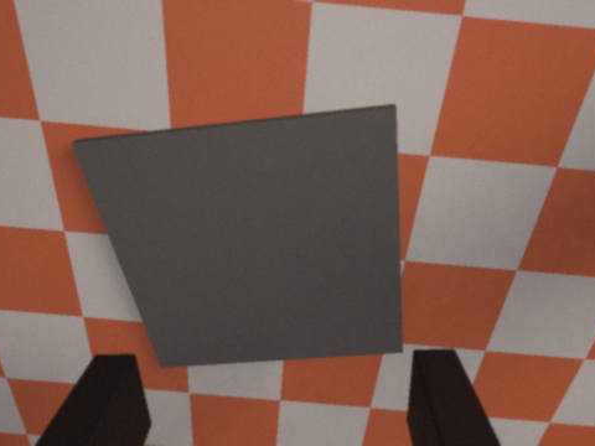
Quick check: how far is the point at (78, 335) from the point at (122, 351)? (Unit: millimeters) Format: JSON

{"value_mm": 16}

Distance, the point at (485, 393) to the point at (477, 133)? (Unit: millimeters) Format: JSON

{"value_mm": 105}

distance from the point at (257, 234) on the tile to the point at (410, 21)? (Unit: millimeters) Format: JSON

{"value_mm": 71}

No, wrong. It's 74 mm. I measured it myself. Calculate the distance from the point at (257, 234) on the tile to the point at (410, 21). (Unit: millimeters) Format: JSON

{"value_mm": 74}

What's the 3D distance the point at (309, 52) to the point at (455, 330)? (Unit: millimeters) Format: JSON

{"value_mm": 109}

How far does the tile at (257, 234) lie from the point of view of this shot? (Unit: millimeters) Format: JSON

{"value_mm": 146}

